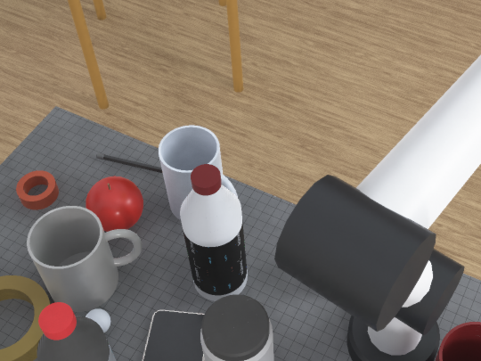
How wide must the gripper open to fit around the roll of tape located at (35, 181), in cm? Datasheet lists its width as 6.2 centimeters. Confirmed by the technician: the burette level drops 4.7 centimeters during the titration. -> 6.2
